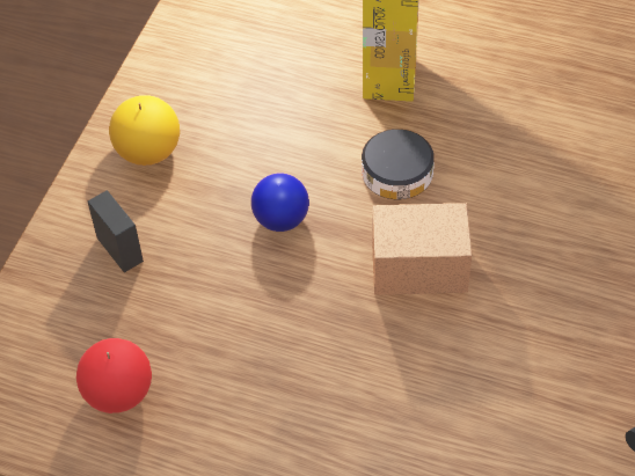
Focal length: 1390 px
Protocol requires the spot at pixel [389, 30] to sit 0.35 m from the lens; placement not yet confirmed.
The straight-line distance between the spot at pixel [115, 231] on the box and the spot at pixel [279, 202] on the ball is 0.18 m.
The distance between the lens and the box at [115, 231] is 1.51 m.
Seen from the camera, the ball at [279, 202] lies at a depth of 1.55 m.
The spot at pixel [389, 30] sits 1.61 m from the camera.
